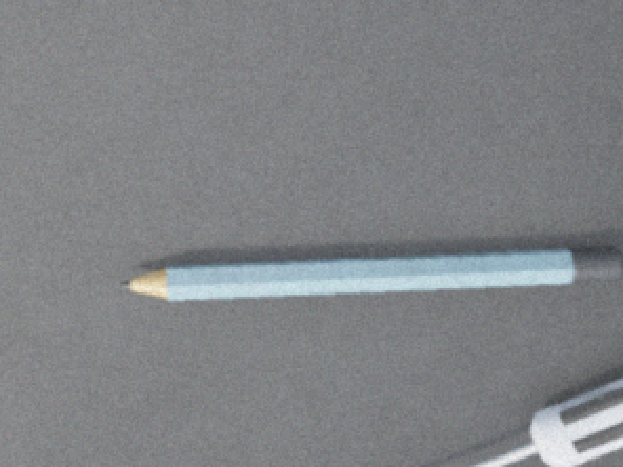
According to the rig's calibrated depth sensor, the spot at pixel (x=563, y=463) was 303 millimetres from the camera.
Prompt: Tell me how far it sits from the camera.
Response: 303 millimetres.

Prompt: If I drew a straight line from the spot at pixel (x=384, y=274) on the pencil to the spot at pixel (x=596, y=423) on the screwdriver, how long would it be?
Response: 88 millimetres.

